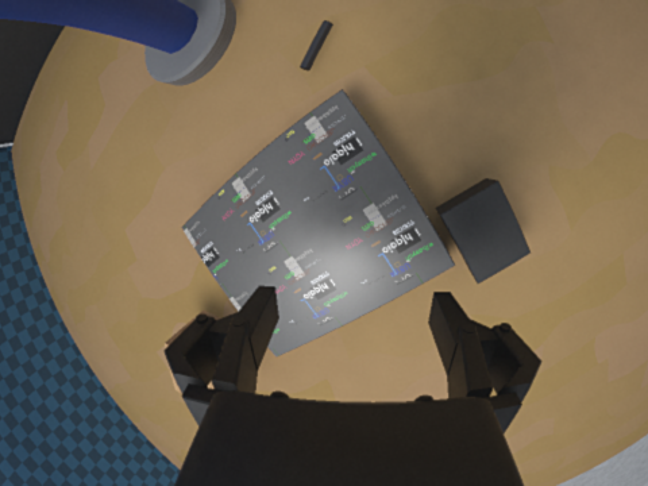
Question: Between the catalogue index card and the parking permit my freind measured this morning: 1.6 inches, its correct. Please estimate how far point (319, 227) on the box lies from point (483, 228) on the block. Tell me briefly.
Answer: ~3.9 inches

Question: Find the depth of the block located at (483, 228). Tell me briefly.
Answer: 5.8 inches or so.

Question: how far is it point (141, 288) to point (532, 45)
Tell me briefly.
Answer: About 16.6 inches.

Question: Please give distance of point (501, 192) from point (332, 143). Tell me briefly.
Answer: That's roughly 4.1 inches.

